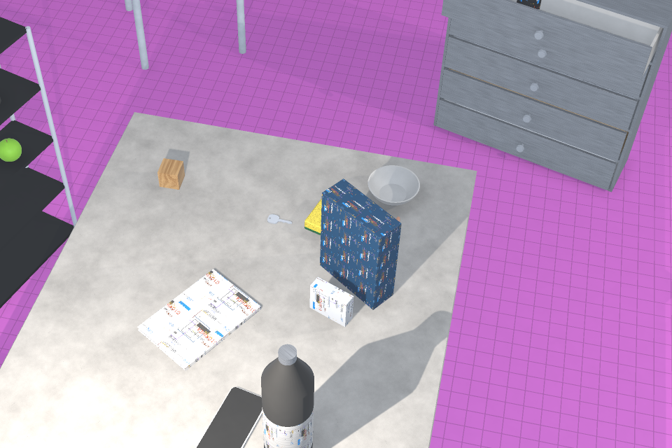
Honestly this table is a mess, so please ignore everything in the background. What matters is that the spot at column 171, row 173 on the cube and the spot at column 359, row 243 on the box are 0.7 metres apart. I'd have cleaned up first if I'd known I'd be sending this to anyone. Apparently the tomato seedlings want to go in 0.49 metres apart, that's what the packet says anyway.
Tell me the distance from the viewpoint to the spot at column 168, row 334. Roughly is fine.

2.7 metres

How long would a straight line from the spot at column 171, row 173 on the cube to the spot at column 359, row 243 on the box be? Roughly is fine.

0.7 metres

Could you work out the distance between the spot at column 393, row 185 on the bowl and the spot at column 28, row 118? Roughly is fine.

2.5 metres

